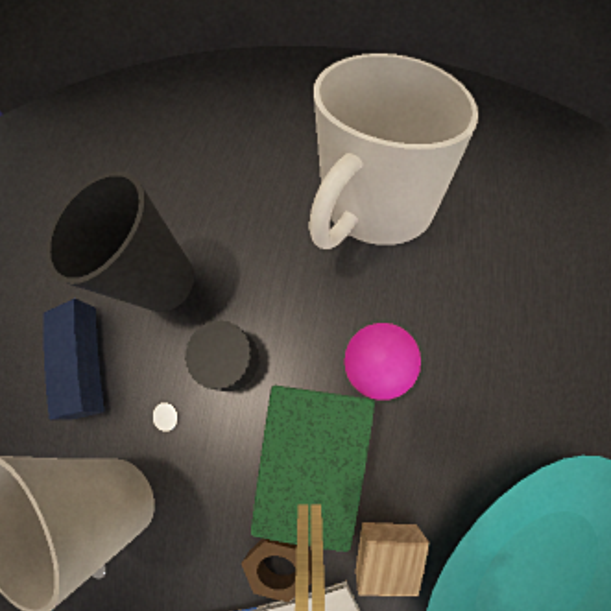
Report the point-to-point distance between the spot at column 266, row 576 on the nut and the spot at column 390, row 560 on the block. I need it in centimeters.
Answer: 8
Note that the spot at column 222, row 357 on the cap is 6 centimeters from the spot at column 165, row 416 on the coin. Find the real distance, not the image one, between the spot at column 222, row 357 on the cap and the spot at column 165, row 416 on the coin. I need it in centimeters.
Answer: 6
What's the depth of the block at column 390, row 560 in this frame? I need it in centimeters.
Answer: 13
